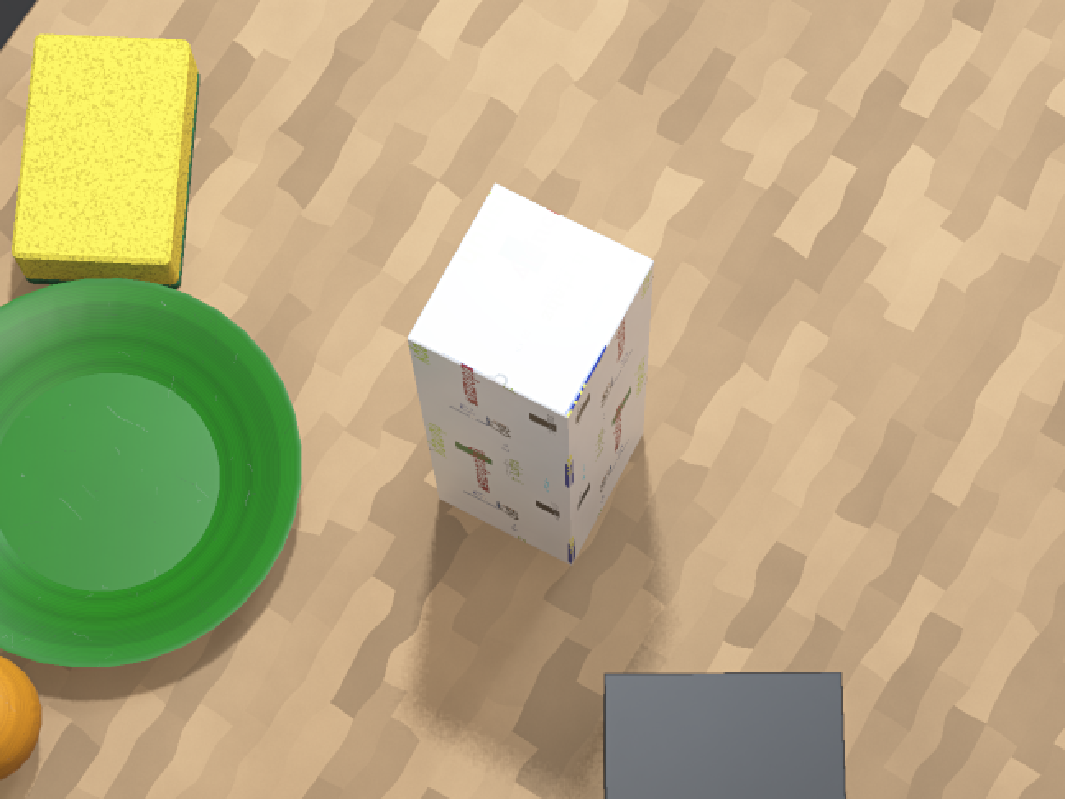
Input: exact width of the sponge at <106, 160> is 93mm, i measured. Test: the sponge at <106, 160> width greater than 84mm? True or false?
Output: true
